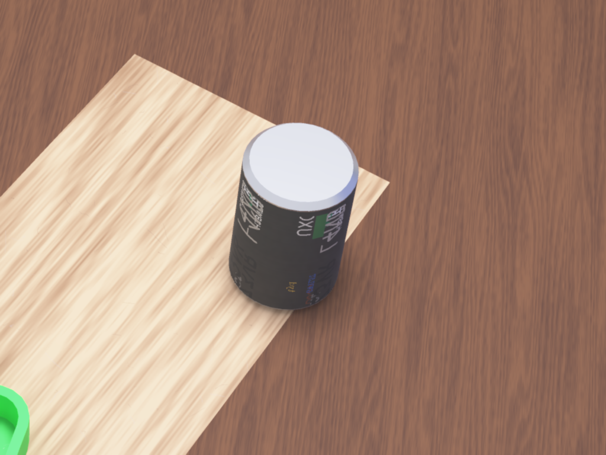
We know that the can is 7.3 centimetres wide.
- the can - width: 7.3 centimetres
